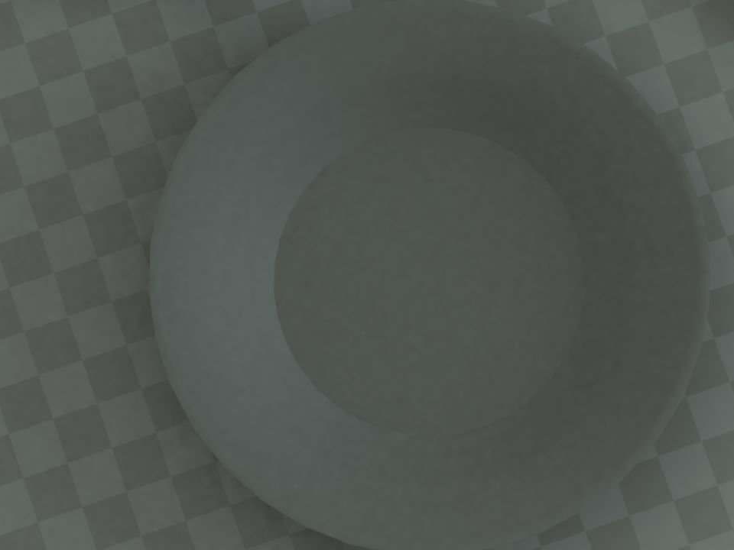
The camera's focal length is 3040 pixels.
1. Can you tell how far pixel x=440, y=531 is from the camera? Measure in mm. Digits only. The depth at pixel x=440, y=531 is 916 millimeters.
916
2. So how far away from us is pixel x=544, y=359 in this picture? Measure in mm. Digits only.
938
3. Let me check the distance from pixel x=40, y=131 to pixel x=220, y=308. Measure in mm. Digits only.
82
